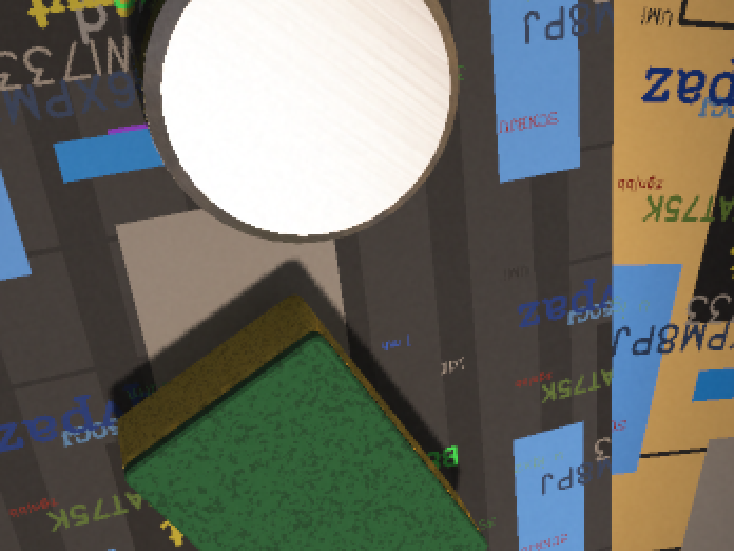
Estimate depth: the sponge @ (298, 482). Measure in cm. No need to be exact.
33

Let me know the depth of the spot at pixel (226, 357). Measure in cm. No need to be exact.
33

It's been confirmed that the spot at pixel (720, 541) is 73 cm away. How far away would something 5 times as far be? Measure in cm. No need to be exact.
365

